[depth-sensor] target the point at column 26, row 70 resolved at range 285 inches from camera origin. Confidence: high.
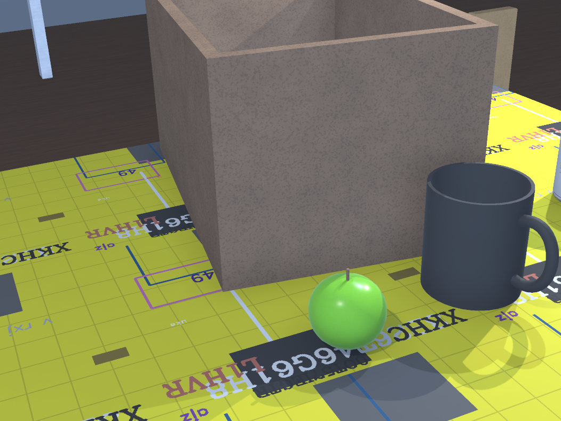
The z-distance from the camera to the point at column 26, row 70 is 285 inches.
